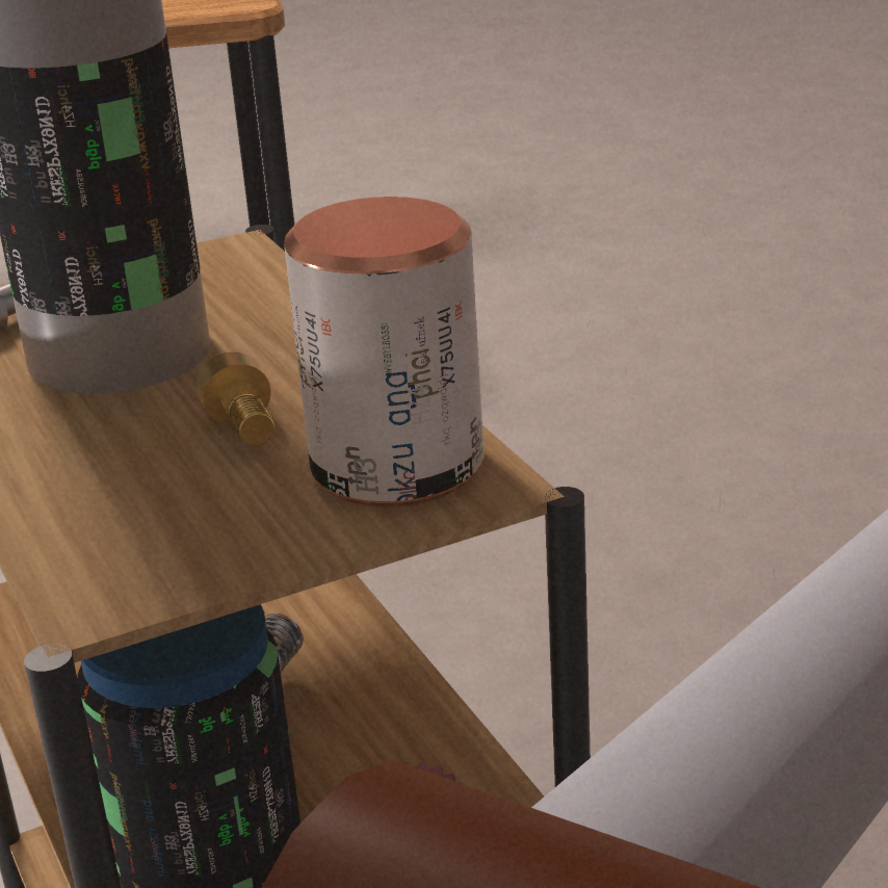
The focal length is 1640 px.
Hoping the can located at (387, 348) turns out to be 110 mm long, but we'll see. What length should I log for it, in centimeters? Around 12.6 centimeters
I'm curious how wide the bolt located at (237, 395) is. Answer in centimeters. Around 2.9 centimeters
